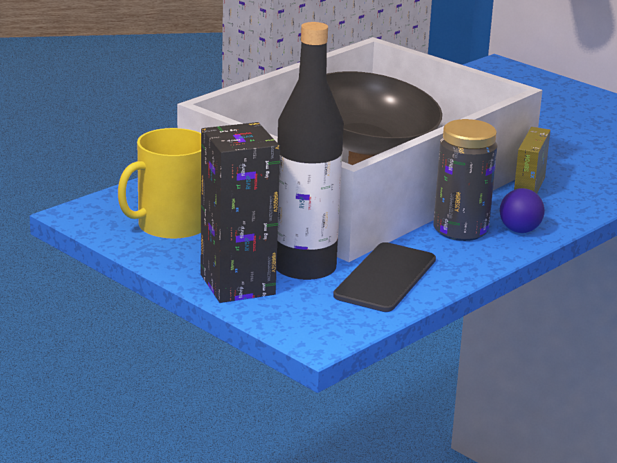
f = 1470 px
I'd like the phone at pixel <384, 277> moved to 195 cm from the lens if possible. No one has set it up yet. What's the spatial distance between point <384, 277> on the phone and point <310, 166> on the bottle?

17 cm

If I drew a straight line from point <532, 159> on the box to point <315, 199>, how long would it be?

38 cm

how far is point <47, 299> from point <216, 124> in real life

157 cm

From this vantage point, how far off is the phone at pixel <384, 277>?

174 cm

